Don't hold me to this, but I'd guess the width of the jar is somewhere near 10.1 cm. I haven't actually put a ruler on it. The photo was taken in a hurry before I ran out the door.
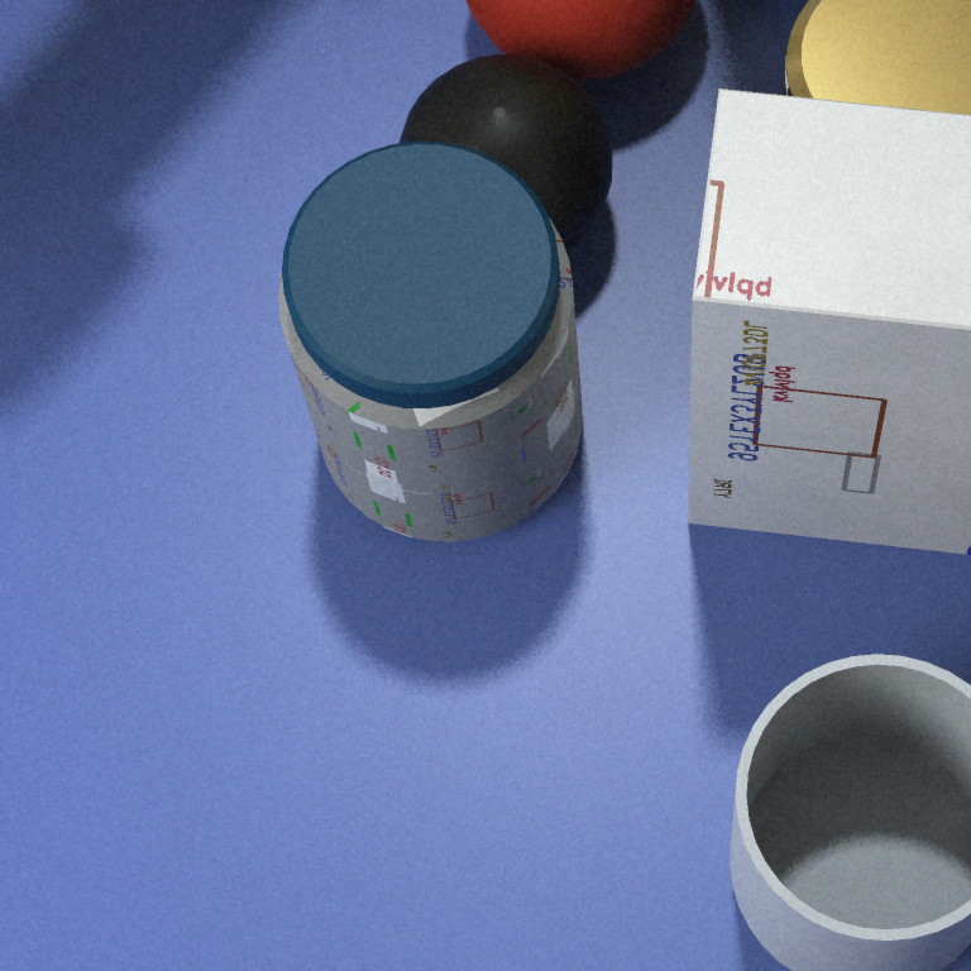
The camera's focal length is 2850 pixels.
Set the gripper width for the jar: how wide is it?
8 cm

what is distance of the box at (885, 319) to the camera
71.4 cm

